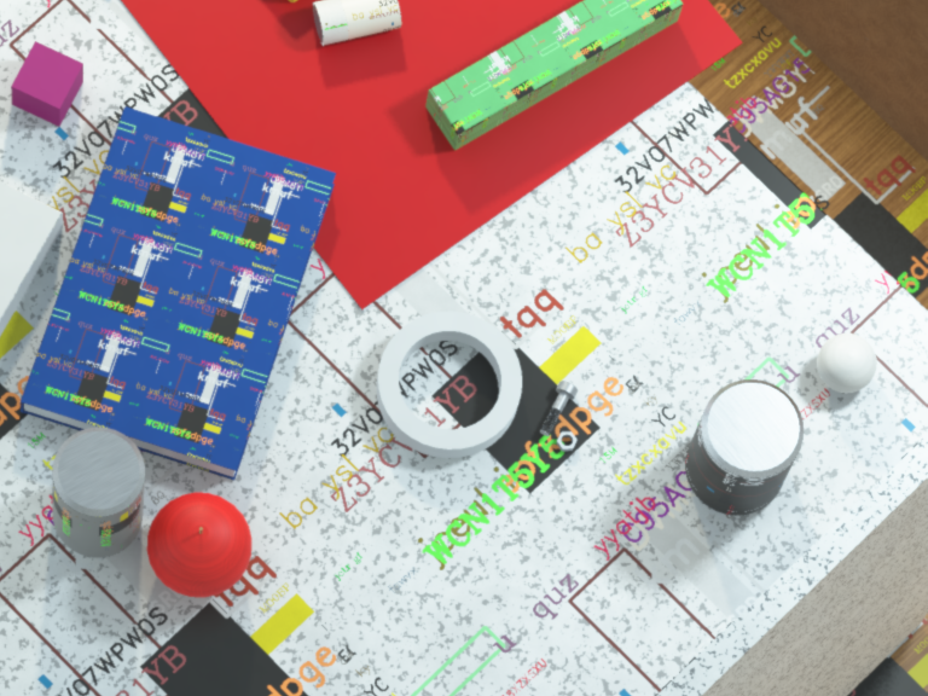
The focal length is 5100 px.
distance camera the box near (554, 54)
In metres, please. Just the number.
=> 3.8
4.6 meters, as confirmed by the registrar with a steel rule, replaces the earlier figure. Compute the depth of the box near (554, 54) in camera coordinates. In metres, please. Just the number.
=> 4.6
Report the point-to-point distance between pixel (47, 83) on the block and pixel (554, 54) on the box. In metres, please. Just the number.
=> 0.5
